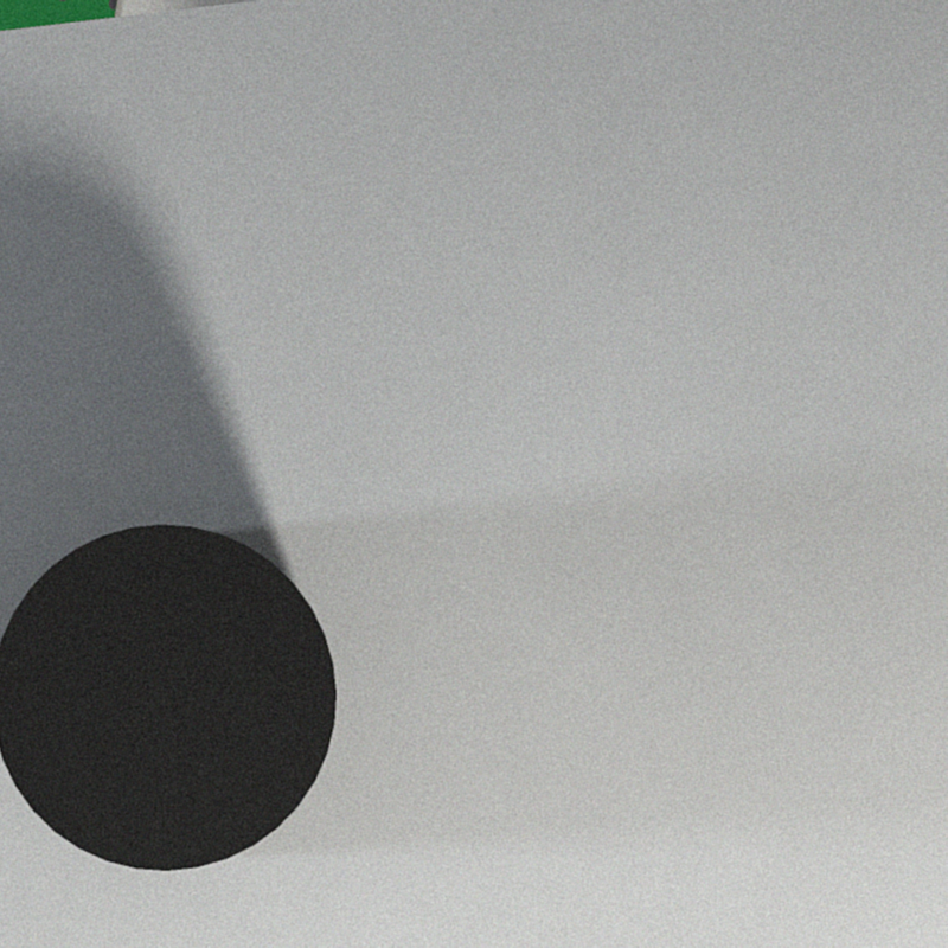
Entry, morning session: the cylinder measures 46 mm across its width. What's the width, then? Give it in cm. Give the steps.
Physical size: about 4.6 cm (from the question)
No estimate is needed, so the answer is 4.6 cm.
